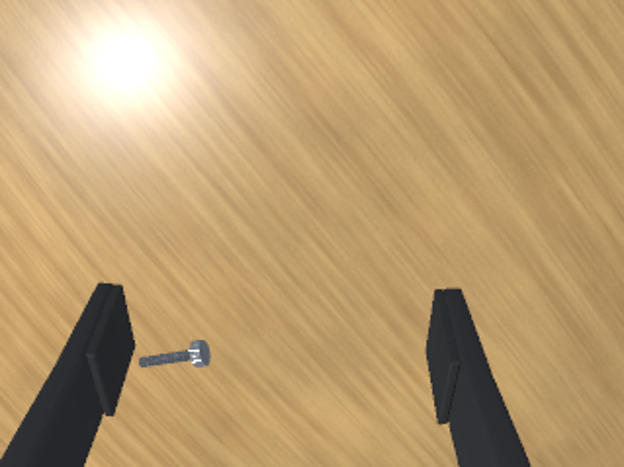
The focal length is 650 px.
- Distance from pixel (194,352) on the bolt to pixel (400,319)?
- around 71 mm
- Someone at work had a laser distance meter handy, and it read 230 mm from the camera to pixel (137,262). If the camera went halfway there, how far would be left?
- 115 mm
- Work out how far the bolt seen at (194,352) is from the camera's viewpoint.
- around 227 mm
